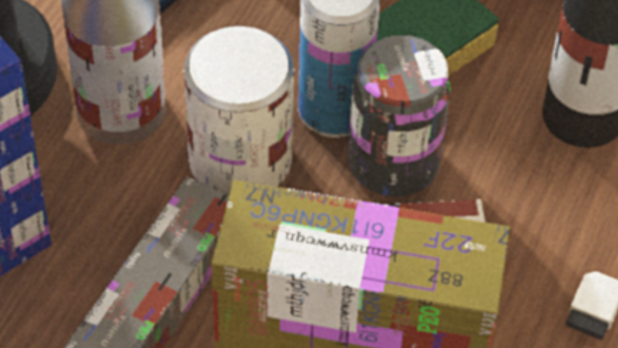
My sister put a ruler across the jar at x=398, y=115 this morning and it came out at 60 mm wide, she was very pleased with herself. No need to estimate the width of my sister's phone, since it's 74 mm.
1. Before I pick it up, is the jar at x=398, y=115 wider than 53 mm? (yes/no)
Yes
